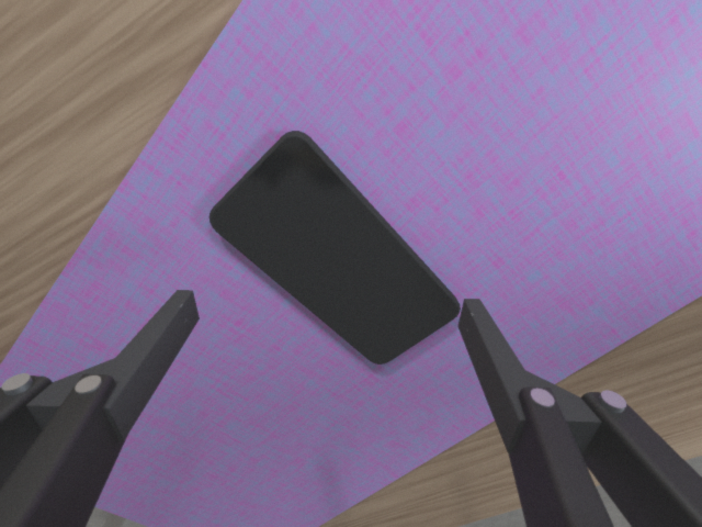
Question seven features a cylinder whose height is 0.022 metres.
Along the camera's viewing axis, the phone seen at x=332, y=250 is 0.189 metres out.
